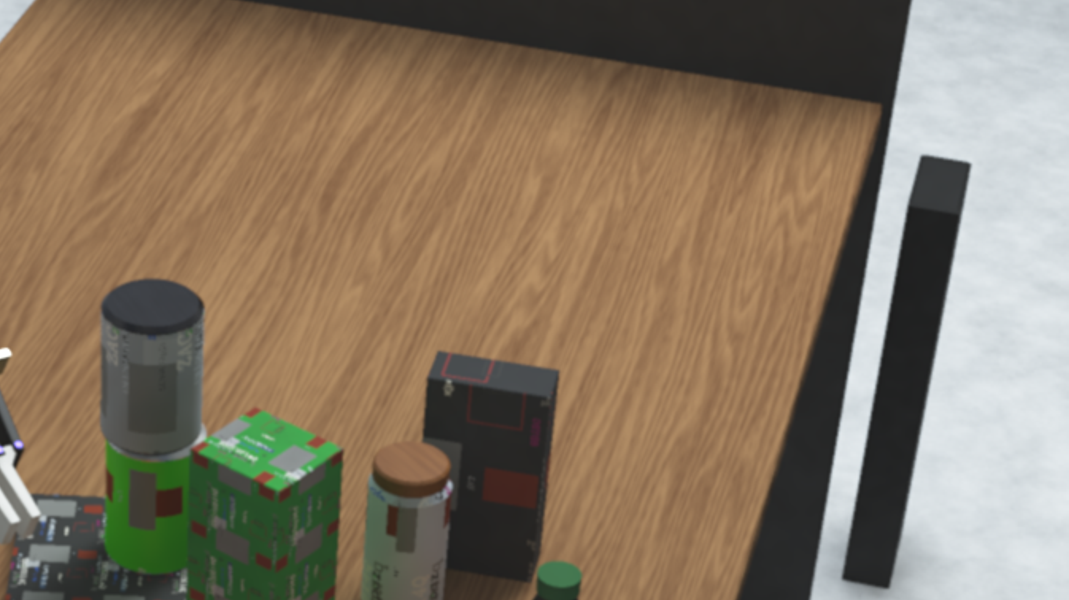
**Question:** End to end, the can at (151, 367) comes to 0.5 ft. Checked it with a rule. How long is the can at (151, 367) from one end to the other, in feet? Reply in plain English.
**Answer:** 0.5 ft.

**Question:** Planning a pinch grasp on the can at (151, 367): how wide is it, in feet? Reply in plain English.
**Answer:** 0.3 ft wide.

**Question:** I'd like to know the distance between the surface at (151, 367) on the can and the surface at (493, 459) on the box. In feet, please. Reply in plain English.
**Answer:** Straight line: 1.1 ft.

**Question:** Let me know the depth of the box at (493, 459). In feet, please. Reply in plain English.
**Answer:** That's 9.2 ft.

